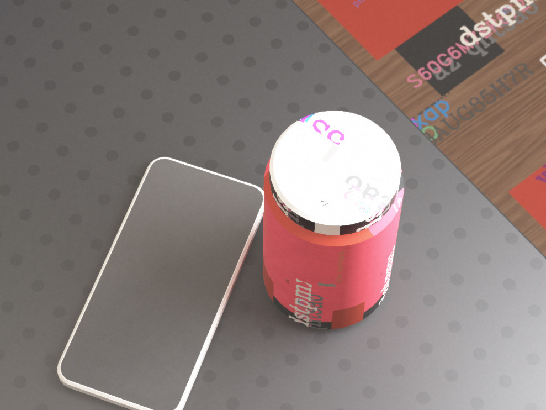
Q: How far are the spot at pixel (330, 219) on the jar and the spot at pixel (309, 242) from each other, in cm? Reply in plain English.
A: They're about 2.4cm apart.
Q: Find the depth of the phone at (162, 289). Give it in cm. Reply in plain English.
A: Its depth is about 100.6cm.
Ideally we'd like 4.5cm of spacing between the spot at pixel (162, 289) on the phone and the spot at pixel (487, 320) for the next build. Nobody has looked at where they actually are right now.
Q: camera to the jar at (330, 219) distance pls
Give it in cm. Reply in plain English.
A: Its depth is about 88.7cm.
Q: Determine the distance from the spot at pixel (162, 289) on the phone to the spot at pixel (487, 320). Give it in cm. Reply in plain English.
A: It comes to 19.1cm.
